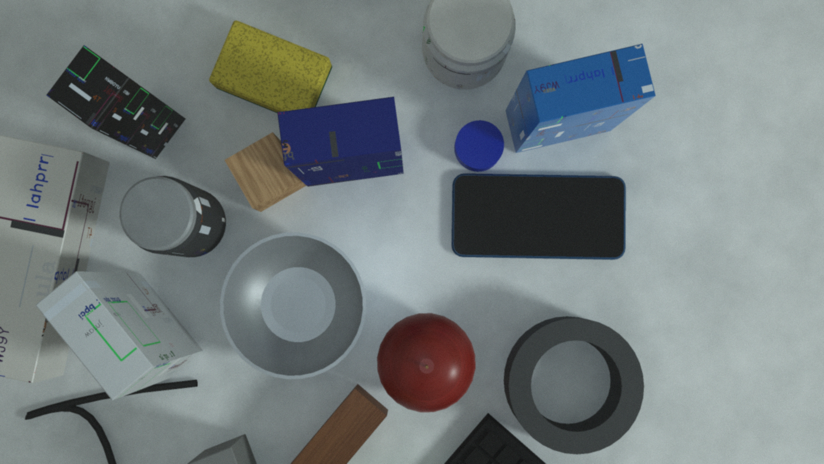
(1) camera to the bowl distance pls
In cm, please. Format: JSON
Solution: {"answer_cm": 87.1}
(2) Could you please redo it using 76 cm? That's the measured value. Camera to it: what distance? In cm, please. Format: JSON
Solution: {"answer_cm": 76}
